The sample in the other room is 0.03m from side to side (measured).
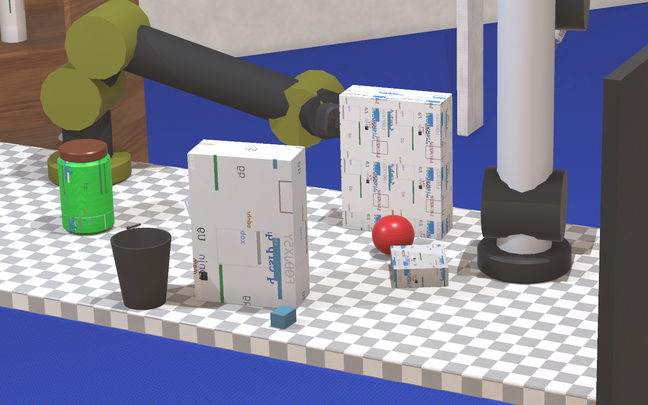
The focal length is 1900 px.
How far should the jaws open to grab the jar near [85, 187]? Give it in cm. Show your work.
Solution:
Distance ≈ 288.5 cm
Endpoints: (60, 189), (112, 185)
Size in pixels = √((112 - 60)² + (189 - 185)²) = 52 px
Real size = distance × size in pixels / focal length = 288.5 × 52 / 1900 = 7.9 cm
